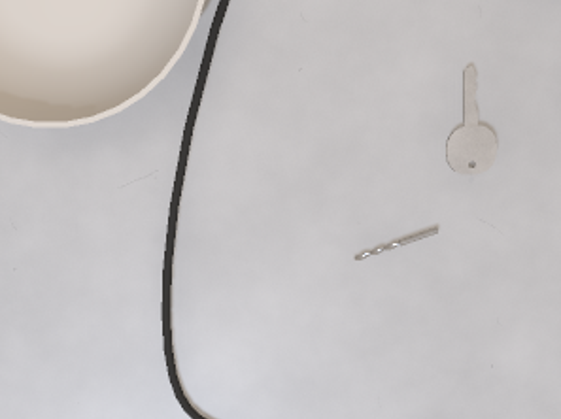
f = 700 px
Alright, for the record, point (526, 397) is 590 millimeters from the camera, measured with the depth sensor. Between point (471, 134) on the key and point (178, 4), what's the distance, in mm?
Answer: 246 mm
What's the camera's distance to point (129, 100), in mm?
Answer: 526 mm
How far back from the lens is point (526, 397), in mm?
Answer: 590 mm
